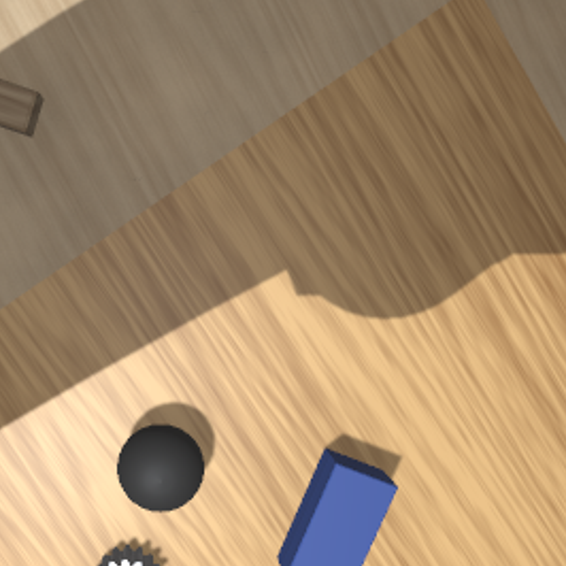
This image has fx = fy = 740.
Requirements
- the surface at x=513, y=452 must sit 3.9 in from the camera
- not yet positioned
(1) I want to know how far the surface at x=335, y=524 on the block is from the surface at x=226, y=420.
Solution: 2.7 in
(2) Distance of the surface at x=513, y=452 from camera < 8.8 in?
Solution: no
